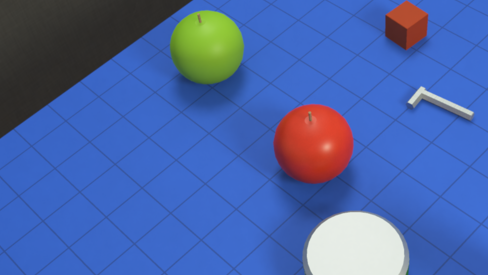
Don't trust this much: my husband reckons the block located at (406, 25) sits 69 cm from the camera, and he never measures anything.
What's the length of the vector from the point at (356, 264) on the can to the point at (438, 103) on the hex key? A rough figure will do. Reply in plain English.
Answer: Estimated: 21 cm.
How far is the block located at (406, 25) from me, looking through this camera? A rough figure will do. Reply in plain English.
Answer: Depth: 72 cm.
